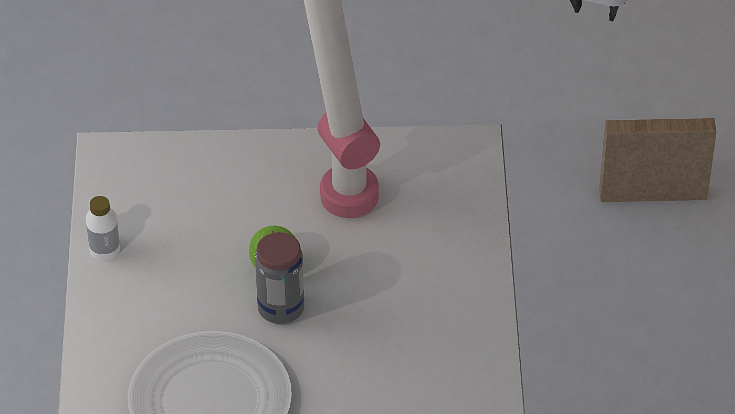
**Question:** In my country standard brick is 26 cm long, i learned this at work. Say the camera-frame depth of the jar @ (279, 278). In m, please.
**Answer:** 3.9

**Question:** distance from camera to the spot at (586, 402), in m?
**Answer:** 5.02

